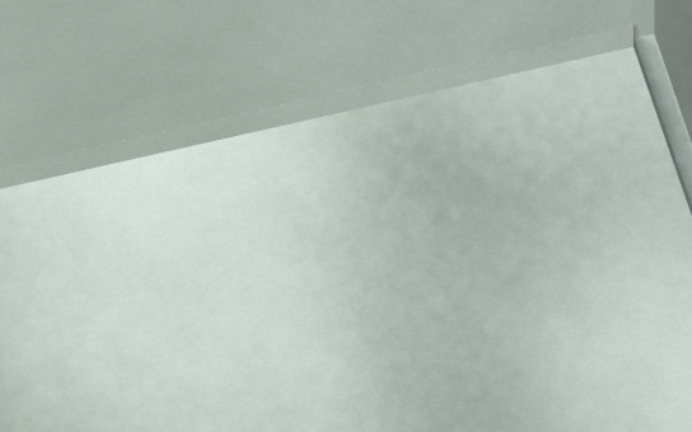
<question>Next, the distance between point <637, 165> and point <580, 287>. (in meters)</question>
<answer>They're about 0.029m apart.</answer>
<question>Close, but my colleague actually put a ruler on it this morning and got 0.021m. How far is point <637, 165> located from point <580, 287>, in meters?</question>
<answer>According to the information above, 0.021m.</answer>
